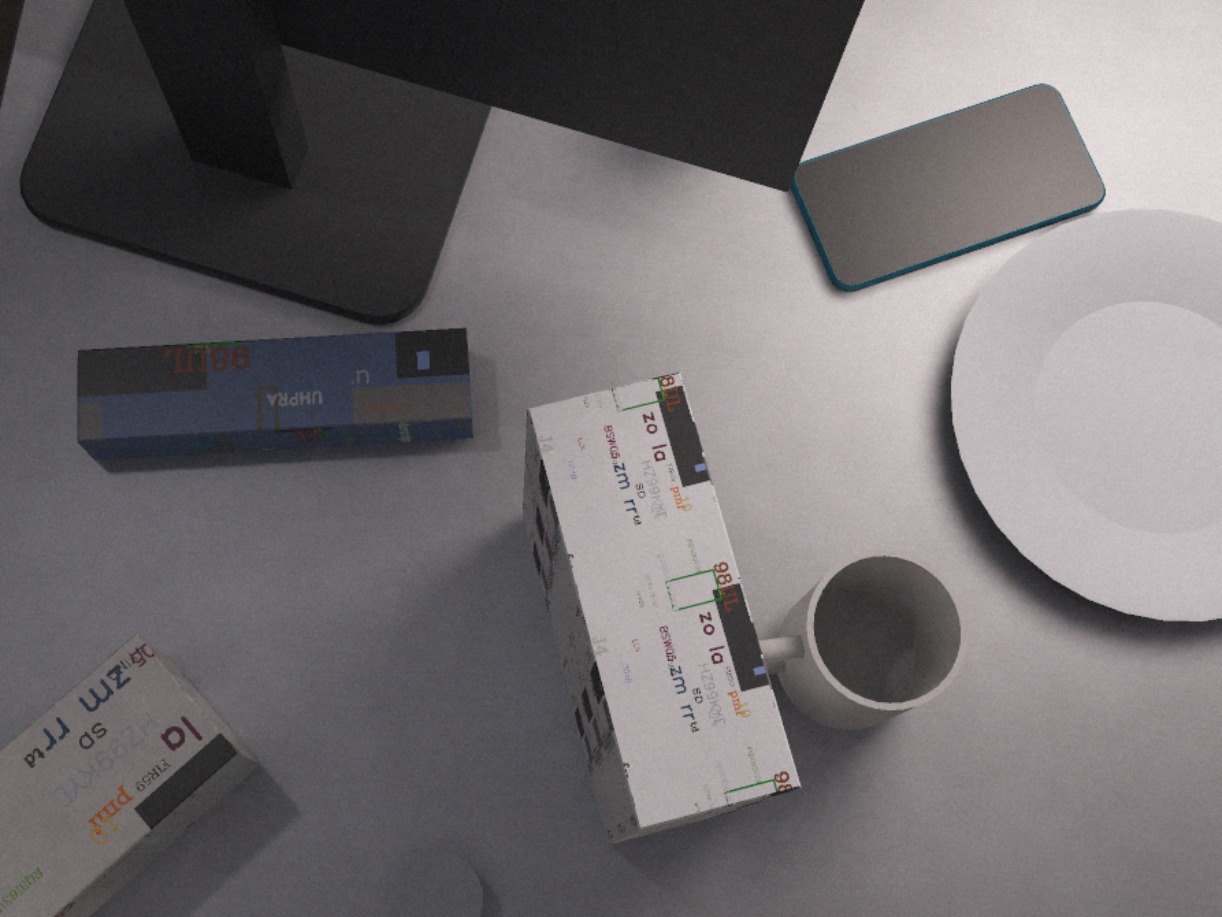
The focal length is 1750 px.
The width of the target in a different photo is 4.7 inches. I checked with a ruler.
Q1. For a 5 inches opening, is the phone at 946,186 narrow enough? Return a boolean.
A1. true

